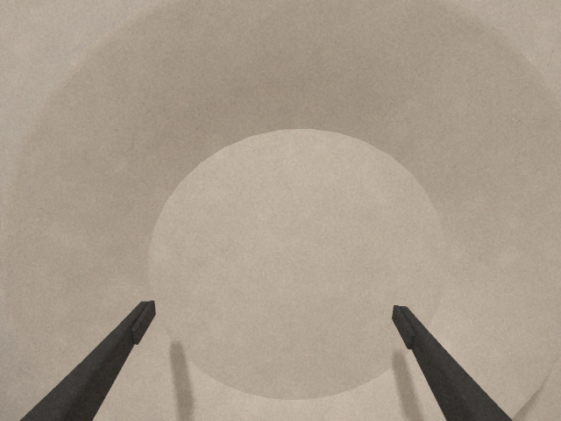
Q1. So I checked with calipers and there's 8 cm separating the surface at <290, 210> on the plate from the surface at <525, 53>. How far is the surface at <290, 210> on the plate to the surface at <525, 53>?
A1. You said it's 8 cm.

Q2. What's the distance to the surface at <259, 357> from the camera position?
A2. The camera is 12 cm from the surface at <259, 357>.

